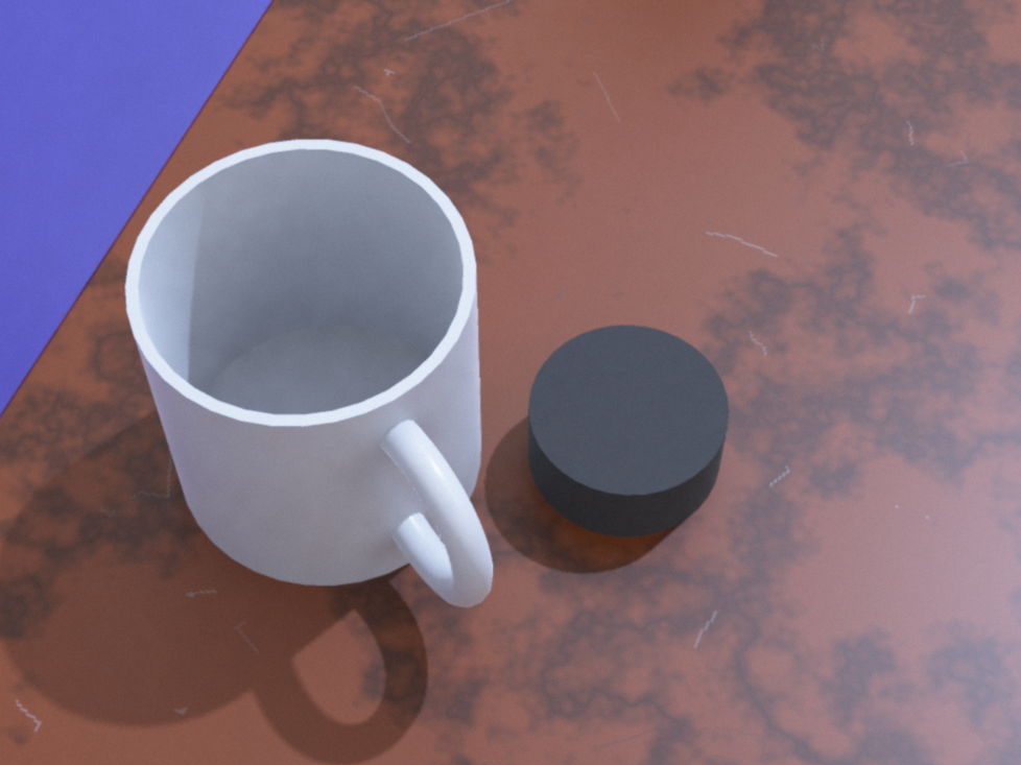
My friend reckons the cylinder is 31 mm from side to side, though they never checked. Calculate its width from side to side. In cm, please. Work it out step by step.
Depth ≈ 49.7 cm
Edge pixels: (528, 431), (726, 431)
Size in pixels = 726 - 528 = 198 px
Focal length ≈ 1870 px
True size = depth · size in pixels / focal length = 49.7 · 198 / 1870 = 5.3 cm
